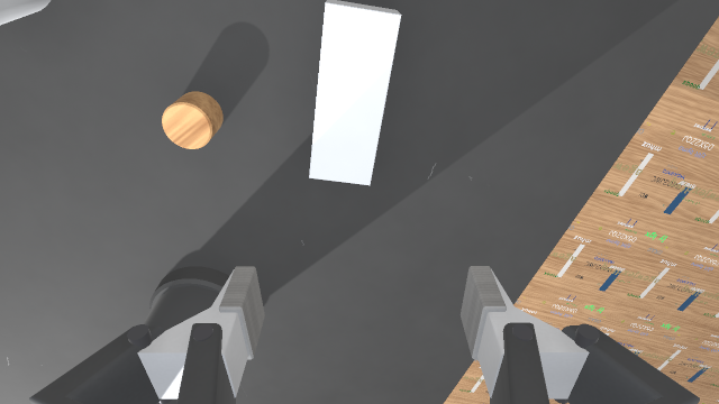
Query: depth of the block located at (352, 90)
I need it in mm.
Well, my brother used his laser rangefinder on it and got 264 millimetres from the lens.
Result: 264 millimetres
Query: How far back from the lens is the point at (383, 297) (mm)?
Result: about 403 millimetres
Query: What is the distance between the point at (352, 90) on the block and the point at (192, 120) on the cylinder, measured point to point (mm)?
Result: about 112 millimetres
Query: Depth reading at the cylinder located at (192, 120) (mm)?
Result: about 274 millimetres
